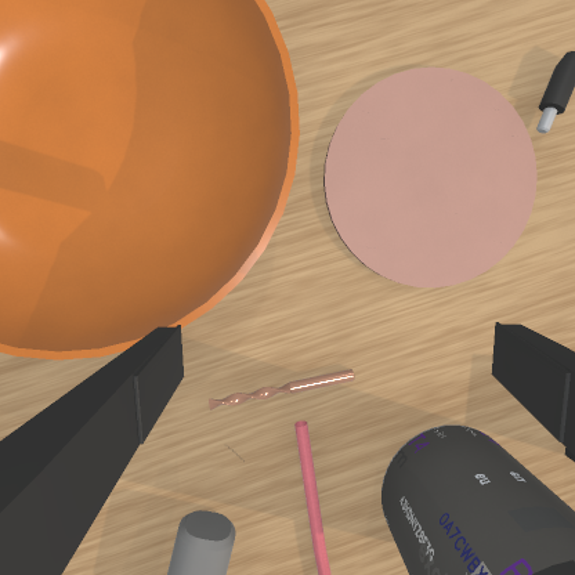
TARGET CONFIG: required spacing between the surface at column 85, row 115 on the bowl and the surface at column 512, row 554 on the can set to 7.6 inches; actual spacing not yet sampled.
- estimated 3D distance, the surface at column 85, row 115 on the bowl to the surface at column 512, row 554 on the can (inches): 8.7
